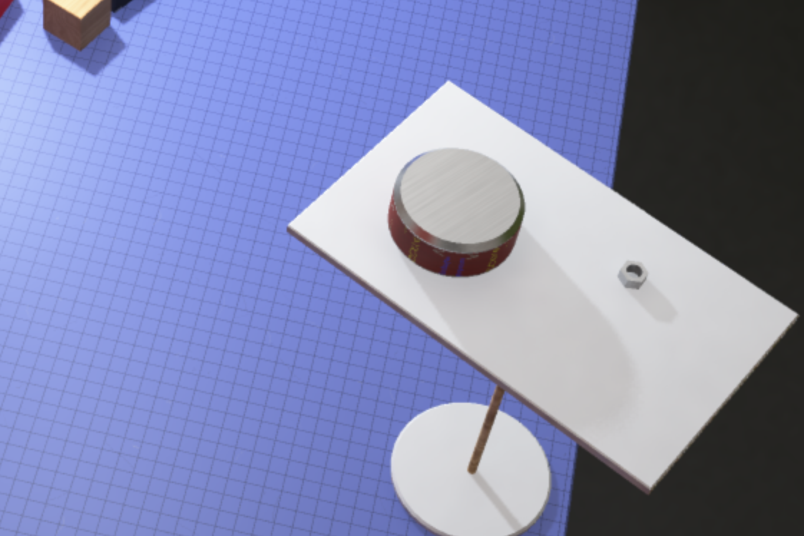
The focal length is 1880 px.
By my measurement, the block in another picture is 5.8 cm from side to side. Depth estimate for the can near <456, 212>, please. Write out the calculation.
True size ≈ 8.2 cm
Edges: (393, 194), (518, 230)
Apparent size = √((518 - 393)² + (230 - 194)²) = 130 px
Depth = focal length · true size / apparent size = 1880 · 8.2 / 130 = 118.6 cm
